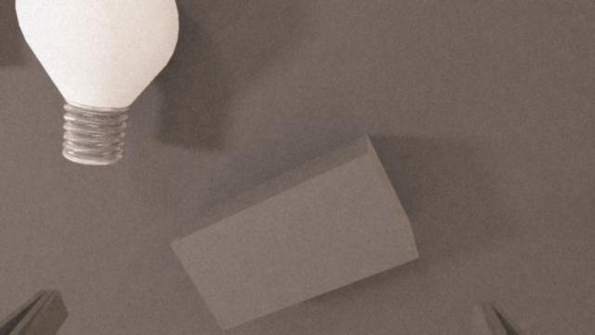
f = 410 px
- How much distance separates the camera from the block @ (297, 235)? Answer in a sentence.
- The camera is 172 mm from the block @ (297, 235).
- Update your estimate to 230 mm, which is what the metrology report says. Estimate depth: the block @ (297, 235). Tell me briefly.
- Based on your figure, 230 mm.
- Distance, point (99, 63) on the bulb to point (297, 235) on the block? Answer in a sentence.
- It comes to 135 mm.
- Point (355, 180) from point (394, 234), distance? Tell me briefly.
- 37 mm
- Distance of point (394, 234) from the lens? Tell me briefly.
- 221 mm.
